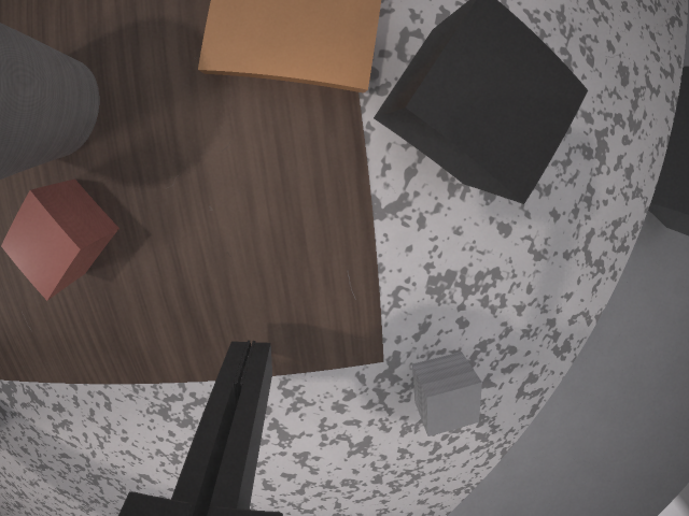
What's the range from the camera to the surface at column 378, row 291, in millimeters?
roughly 166 millimeters
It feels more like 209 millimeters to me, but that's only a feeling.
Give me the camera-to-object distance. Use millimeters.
roughly 166 millimeters
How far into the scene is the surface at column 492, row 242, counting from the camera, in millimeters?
roughly 165 millimeters
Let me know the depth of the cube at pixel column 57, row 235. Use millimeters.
roughly 109 millimeters
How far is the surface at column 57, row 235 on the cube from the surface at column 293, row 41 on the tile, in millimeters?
roughly 119 millimeters
